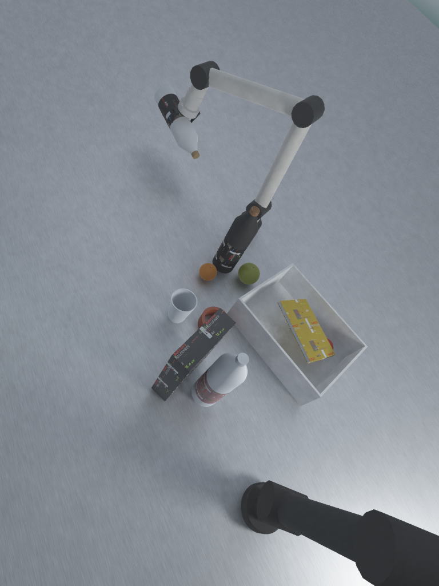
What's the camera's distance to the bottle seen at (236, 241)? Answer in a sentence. The camera sees the bottle seen at (236, 241) at a depth of 119.6 centimeters.
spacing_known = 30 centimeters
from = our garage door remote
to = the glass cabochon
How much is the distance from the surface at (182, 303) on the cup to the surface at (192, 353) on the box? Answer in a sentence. A string stretched from the surface at (182, 303) on the cup to the surface at (192, 353) on the box would measure 36.9 centimeters.
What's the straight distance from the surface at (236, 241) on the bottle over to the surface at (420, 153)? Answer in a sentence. Taking depth into account, the surface at (236, 241) on the bottle and the surface at (420, 153) are 199.2 centimeters apart.
